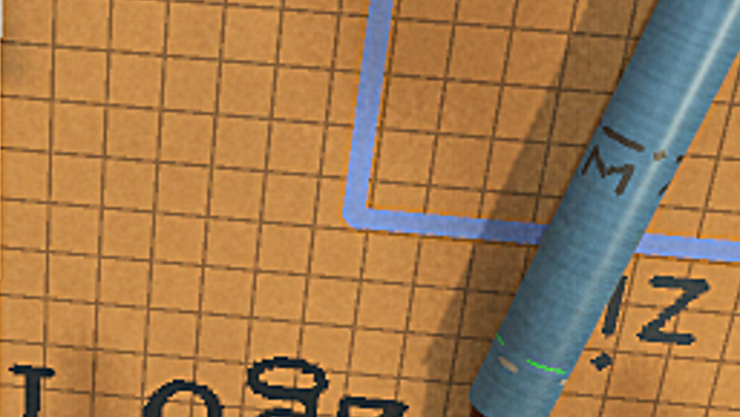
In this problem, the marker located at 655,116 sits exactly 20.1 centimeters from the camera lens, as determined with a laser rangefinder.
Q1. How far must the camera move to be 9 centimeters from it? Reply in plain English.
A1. That comes to 11.1 centimeters.

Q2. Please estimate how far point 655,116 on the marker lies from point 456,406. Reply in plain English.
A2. I get 6 centimeters.

